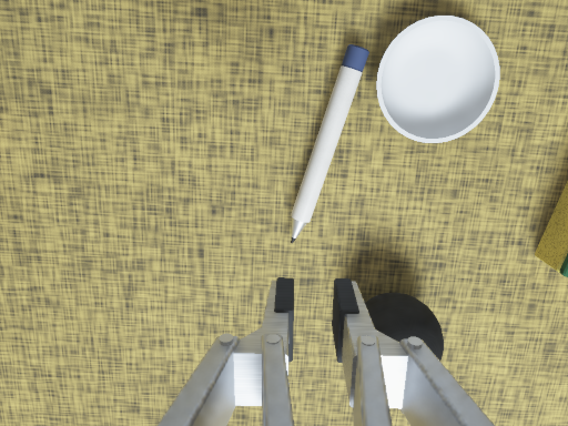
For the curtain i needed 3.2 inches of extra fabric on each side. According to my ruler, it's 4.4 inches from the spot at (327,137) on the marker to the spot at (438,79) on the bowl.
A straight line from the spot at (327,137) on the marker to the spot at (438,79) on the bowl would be 4.4 inches long.
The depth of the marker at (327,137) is 14.4 inches.
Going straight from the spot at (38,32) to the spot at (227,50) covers 6.5 inches.
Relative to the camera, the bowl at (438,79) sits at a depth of 14.4 inches.
